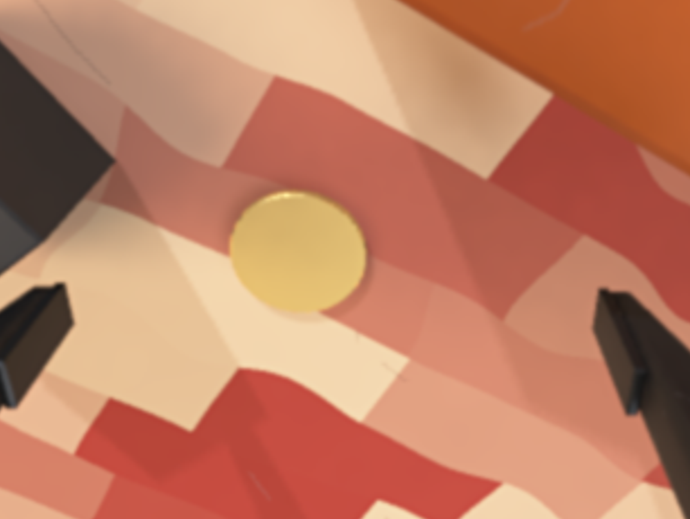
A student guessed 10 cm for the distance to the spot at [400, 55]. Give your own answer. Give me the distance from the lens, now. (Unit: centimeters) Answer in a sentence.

It's 11.9 cm away.

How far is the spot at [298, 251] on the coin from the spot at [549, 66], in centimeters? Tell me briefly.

Approximately 7.7 cm.

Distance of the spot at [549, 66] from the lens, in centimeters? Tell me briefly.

Roughly 6.5 cm.

